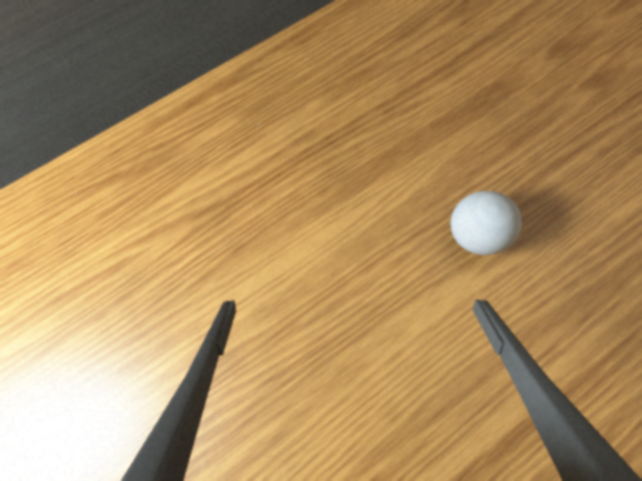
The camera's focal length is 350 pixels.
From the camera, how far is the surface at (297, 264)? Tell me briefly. 345 mm, roughly.
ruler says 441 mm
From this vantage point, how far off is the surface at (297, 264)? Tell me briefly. 441 mm from the camera.
